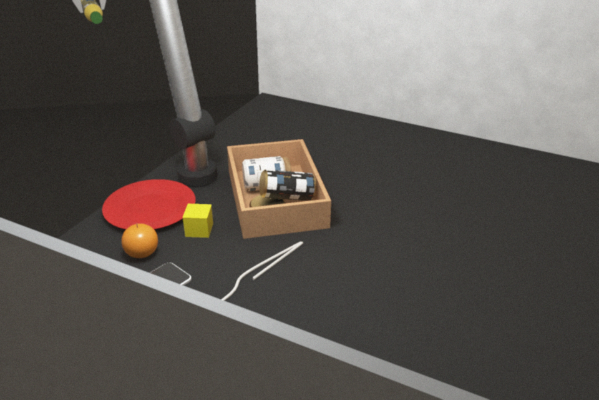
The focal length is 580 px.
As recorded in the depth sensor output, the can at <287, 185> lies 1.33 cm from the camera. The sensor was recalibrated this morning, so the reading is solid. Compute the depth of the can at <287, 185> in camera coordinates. That 1.33 cm doesn't fit this picture. I'd estimate 1.33 meters.
